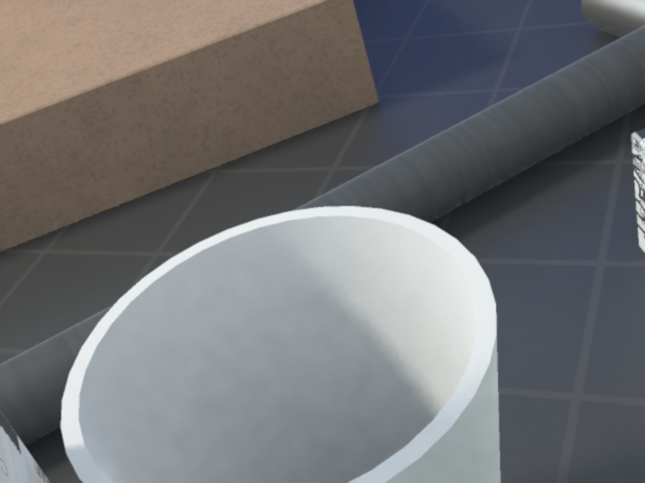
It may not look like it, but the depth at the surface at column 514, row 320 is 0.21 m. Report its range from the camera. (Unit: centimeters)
21 cm
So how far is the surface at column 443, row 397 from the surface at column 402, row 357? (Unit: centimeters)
0.9 cm
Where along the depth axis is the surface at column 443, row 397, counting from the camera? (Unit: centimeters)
14.5 cm
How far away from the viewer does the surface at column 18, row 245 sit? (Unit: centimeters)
29.6 cm
